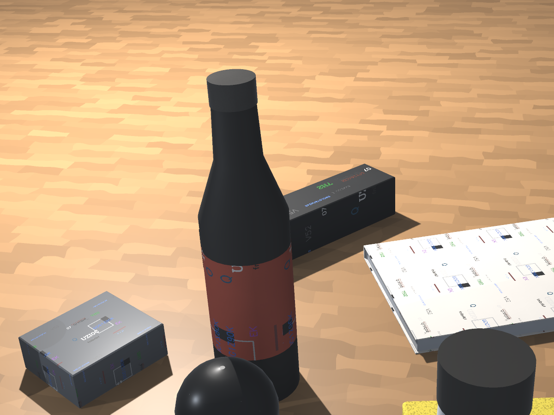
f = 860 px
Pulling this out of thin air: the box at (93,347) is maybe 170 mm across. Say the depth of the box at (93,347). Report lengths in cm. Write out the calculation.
True size: about 9.0 cm
Endpoints: (40, 378), (145, 313)
Size in the image = sqrt((145 - 40)^2 + (378 - 313)^2) = 123 px
Depth = focal length * true size / size in the image = 860 * 9.0 / 123 = 62.9 cm
